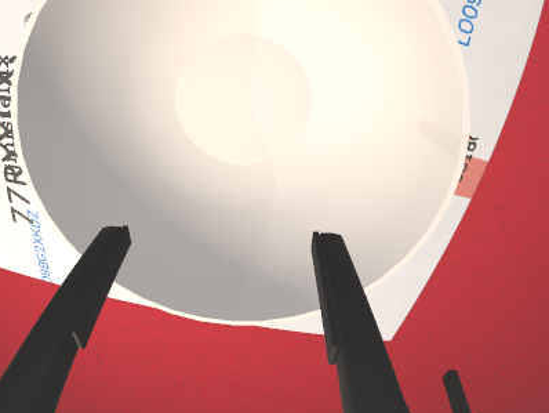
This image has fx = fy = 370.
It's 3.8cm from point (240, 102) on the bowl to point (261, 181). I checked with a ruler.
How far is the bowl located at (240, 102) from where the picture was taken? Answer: 15.3cm.
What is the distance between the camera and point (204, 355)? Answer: That's 128.2cm.
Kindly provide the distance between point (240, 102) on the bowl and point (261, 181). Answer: It's 3.8cm.
